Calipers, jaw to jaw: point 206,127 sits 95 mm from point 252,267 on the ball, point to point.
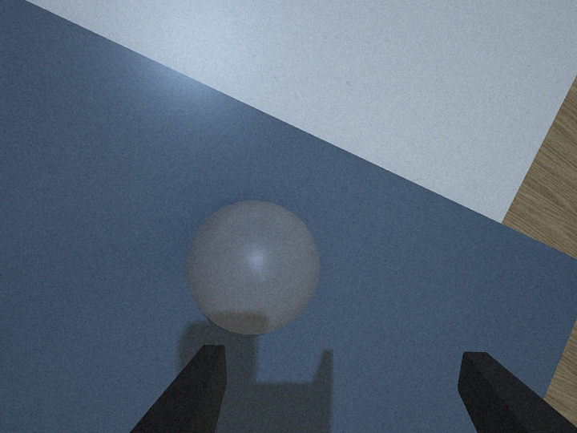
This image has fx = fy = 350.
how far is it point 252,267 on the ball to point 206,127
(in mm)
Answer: 95 mm
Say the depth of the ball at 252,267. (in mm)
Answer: 147 mm
